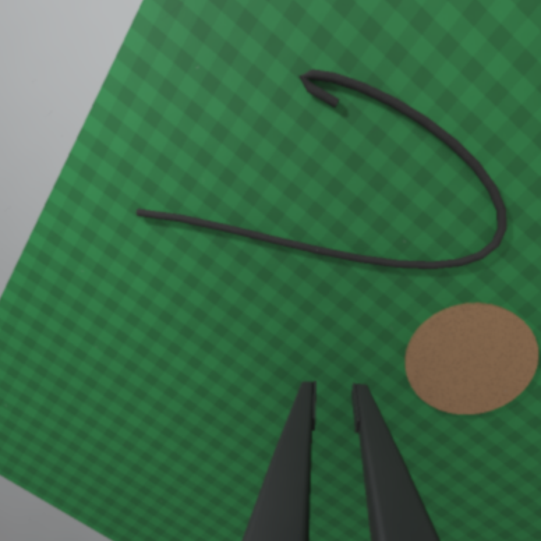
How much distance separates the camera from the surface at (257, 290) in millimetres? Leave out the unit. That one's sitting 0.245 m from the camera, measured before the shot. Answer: 245
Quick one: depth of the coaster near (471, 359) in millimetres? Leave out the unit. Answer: 221
